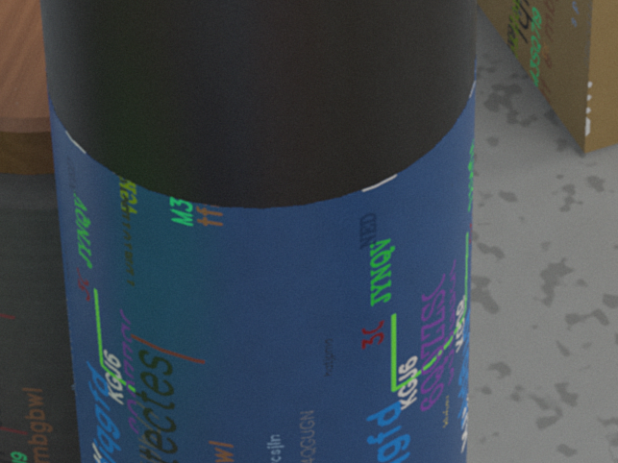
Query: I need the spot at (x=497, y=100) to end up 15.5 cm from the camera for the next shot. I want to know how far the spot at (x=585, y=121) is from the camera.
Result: Around 79.4 cm.
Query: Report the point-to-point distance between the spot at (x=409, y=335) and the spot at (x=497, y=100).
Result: About 21.6 cm.
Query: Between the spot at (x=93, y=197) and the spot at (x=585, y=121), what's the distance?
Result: Straight line: 23 cm.
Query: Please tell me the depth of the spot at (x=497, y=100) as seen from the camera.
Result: Roughly 81.6 cm from the viewpoint.
